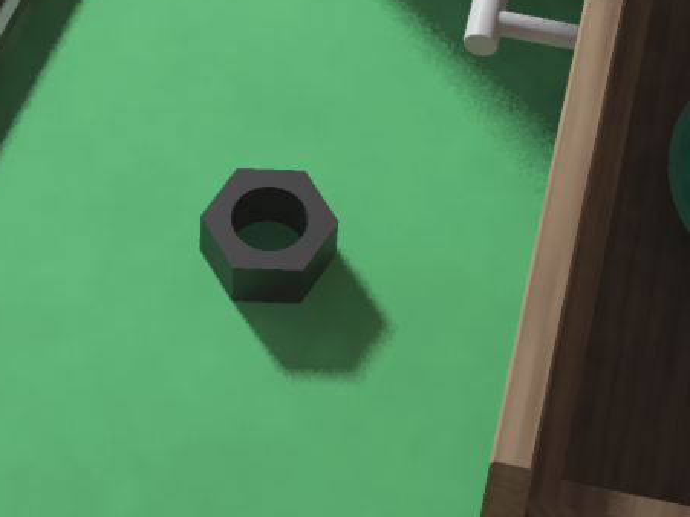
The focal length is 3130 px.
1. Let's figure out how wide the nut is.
Roughly 4.3 centimetres.
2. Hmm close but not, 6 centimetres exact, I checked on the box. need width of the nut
6 centimetres.
